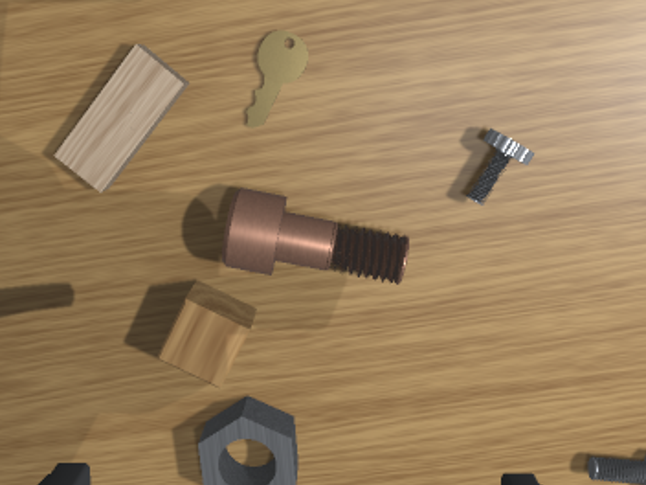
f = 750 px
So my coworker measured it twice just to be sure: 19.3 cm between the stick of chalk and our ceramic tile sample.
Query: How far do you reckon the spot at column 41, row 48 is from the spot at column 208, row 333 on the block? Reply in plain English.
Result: The Euclidean distance from the spot at column 208, row 333 on the block to the spot at column 41, row 48 measures 12.7 cm.
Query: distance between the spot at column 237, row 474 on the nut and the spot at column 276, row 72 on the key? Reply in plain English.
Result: Going straight from the spot at column 237, row 474 on the nut to the spot at column 276, row 72 on the key covers 16.9 cm.
